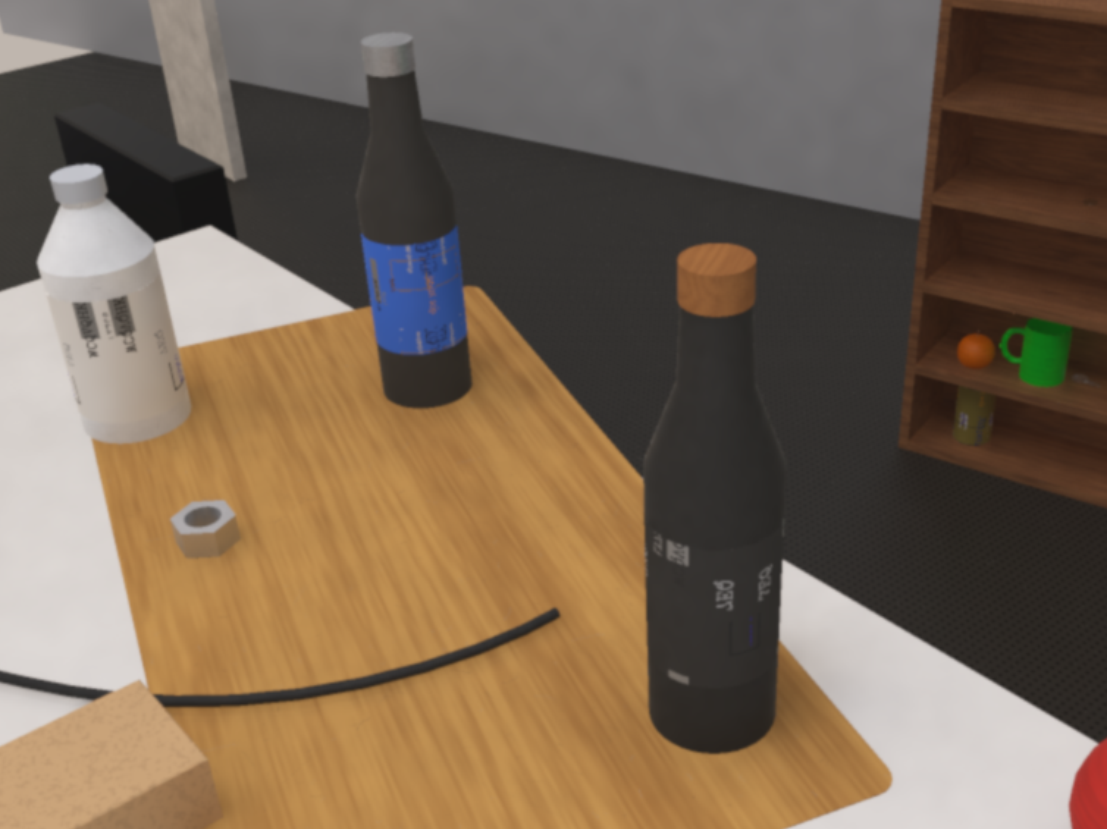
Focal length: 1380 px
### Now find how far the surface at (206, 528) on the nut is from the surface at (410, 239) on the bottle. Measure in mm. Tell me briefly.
roughly 215 mm

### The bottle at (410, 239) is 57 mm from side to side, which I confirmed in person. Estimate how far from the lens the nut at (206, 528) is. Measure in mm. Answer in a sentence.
It's 766 mm away.

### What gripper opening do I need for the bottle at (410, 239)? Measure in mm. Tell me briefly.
Based on your figure, 57 mm.

